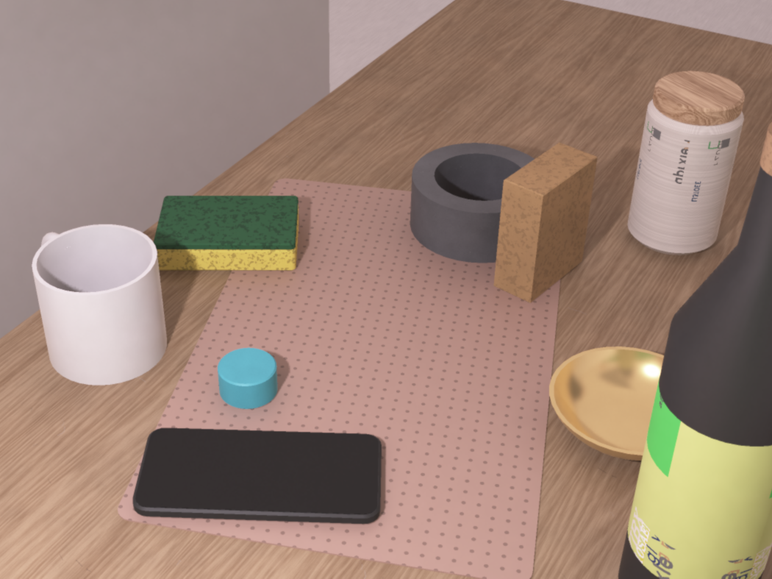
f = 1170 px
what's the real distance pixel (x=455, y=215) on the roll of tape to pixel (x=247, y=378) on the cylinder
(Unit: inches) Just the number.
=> 9.3
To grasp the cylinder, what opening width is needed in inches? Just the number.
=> 1.6
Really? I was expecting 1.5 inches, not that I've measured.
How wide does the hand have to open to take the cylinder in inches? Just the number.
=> 1.6
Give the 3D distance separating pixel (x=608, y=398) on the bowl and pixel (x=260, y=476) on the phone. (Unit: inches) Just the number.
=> 9.9
